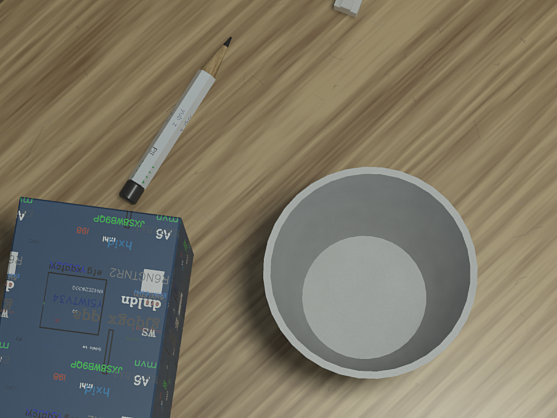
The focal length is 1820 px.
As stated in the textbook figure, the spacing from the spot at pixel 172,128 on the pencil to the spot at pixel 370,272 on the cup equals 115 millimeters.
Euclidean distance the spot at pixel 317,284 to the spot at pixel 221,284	45 millimeters
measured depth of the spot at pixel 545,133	862 millimeters
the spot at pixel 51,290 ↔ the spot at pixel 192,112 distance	142 millimeters
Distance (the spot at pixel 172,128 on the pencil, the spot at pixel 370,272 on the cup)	115 millimeters
